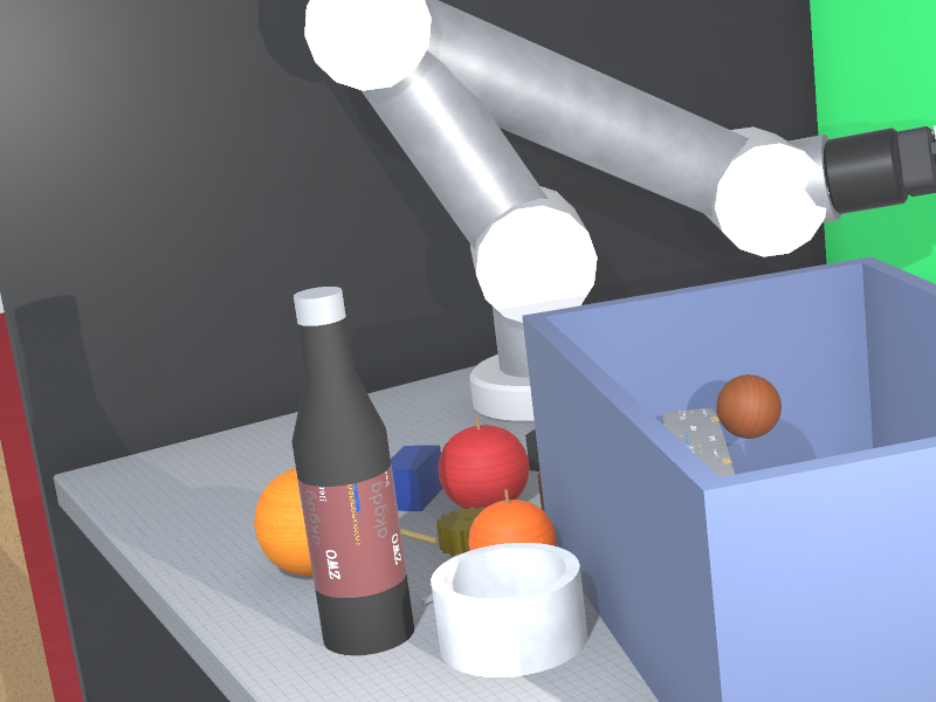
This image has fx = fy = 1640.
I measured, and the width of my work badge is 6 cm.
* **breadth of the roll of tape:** 9 cm
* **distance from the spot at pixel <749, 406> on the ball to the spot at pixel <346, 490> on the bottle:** 27 cm
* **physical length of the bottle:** 23 cm
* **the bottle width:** 6 cm
